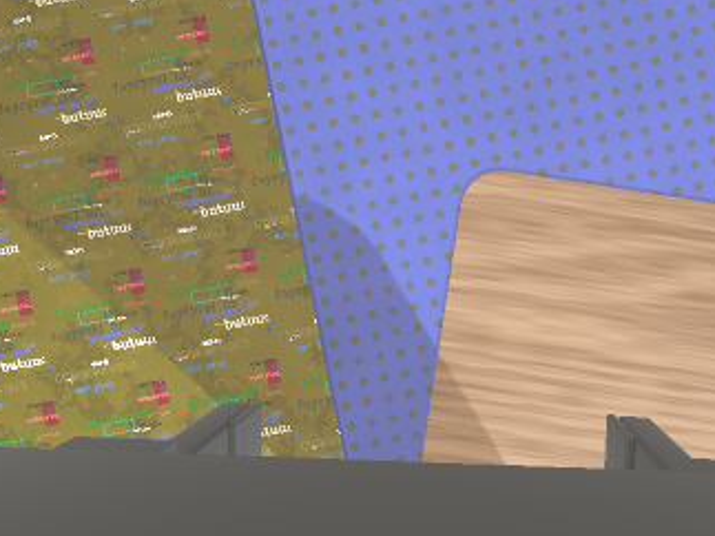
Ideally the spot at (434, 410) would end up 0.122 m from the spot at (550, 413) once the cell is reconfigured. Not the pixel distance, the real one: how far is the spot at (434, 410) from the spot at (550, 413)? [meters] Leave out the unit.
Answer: 0.052
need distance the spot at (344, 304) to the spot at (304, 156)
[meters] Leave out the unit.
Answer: 0.068
